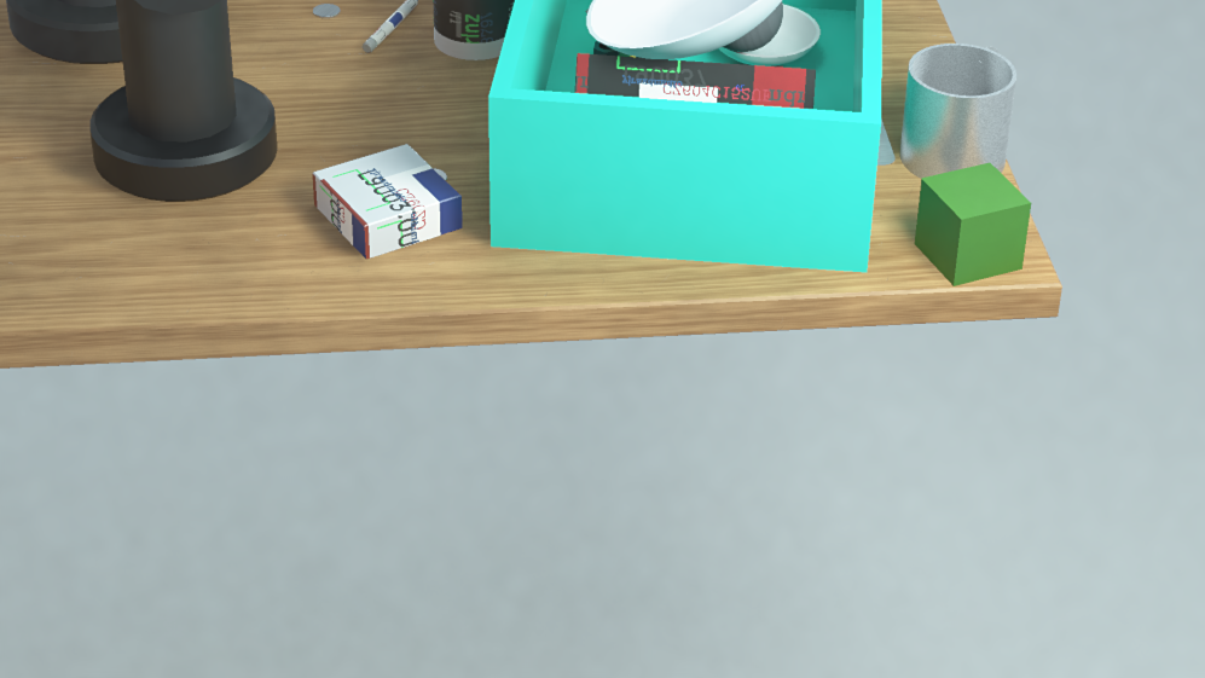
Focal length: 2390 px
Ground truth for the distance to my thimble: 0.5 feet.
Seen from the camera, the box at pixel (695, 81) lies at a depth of 5.6 feet.
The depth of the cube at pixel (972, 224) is 5.3 feet.
